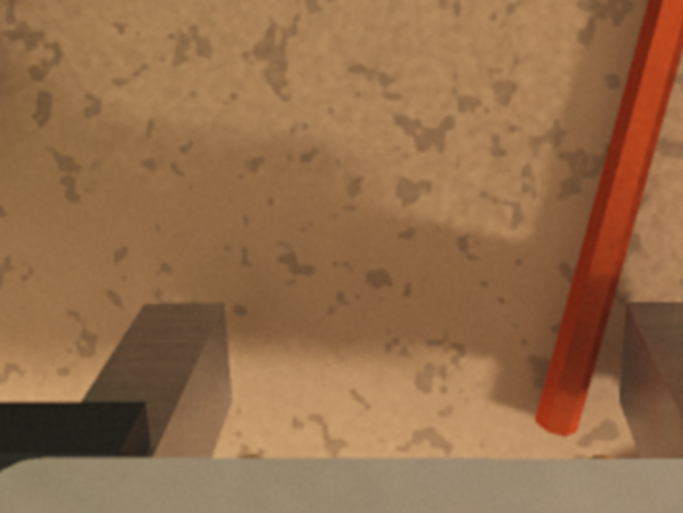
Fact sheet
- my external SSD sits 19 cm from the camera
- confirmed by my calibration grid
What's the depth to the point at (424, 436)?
15.6 cm.
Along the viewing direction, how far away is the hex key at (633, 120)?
13.5 cm.
